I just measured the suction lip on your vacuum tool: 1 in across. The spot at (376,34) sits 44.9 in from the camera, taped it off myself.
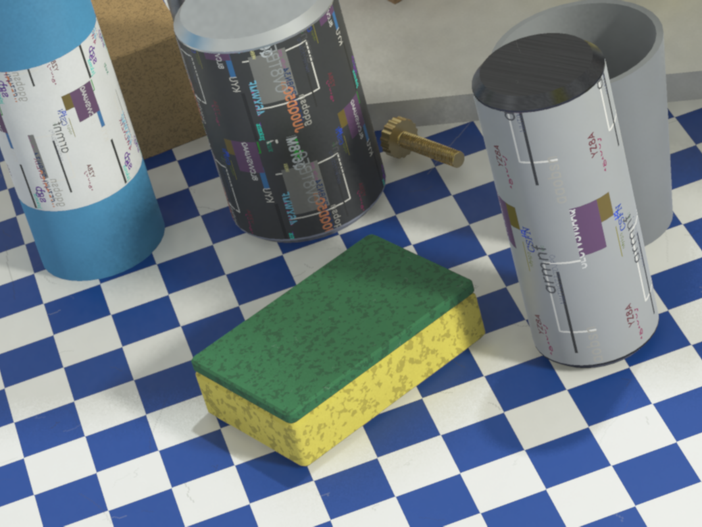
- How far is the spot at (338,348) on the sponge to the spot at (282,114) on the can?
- 4.4 in
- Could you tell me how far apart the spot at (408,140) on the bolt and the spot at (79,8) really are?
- 5.7 in
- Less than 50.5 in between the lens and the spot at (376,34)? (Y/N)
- Y
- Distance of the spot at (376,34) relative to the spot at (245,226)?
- 5 in
